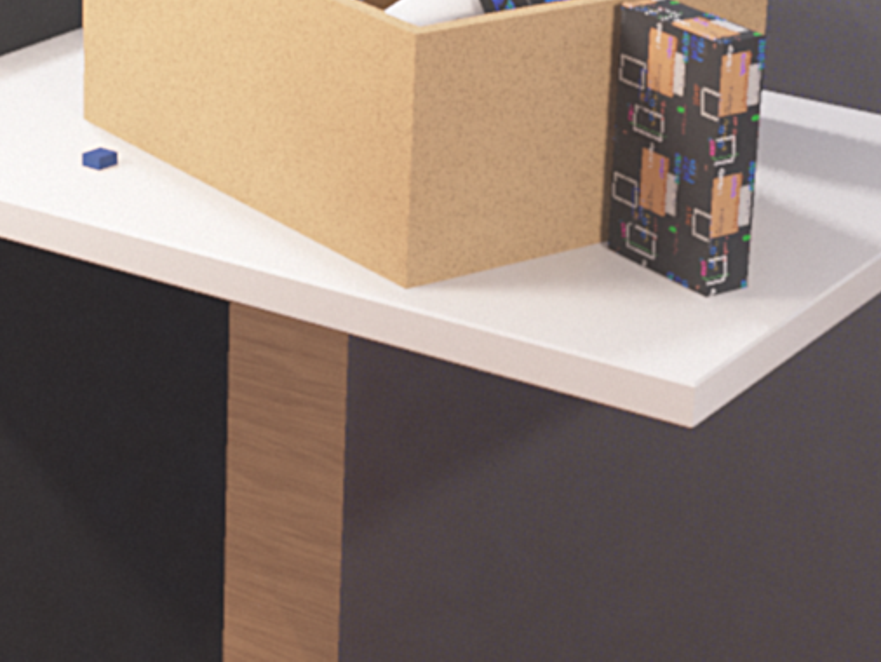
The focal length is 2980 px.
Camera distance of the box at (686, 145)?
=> Around 1.9 m
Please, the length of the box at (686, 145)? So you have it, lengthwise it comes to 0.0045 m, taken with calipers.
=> It looks closer to 0.18 m, so I'd double-check that 0.0045 m.
